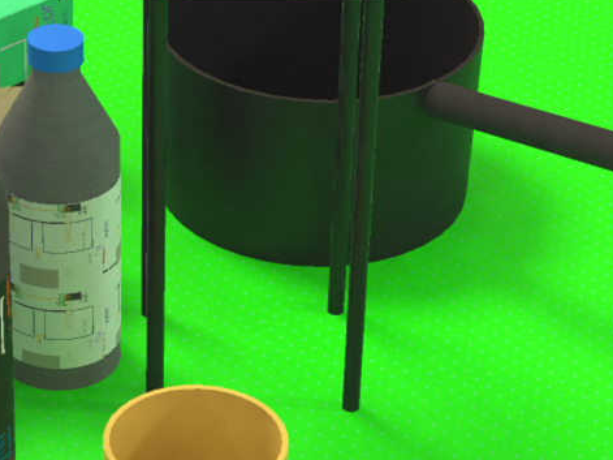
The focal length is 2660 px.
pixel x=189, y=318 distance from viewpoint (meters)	1.55
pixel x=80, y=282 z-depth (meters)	1.45
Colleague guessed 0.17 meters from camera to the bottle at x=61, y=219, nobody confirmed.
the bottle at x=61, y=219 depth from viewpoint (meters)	1.42
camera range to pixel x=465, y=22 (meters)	1.65
